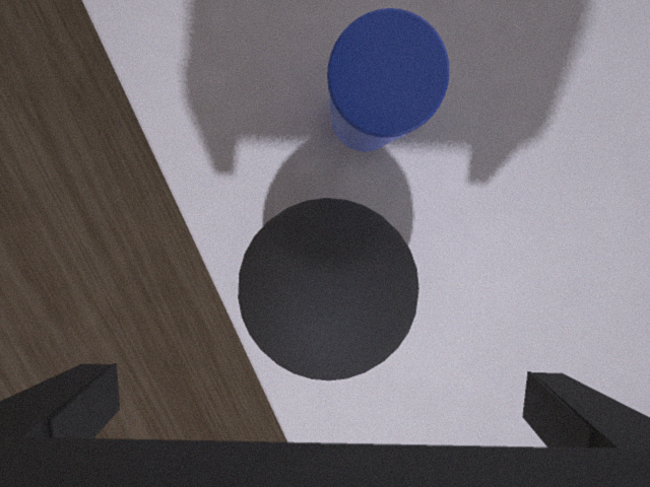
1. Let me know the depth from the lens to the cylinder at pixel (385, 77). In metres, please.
0.1 m.
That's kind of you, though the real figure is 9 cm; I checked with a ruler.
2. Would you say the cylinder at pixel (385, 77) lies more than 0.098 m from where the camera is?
No.
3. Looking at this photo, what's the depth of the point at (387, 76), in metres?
0.09 m.
